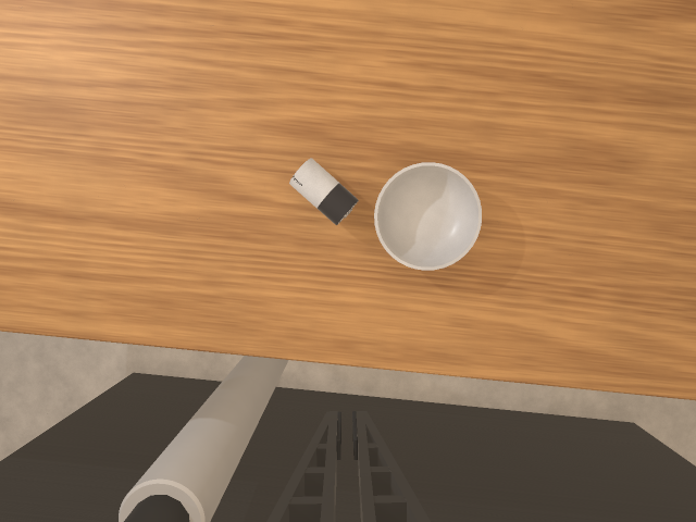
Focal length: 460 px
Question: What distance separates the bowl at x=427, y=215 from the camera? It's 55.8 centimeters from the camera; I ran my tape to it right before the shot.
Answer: 55.8 centimeters

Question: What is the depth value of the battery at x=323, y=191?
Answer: ~52.3 centimeters

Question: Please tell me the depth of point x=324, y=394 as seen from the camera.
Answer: ~158.3 centimeters

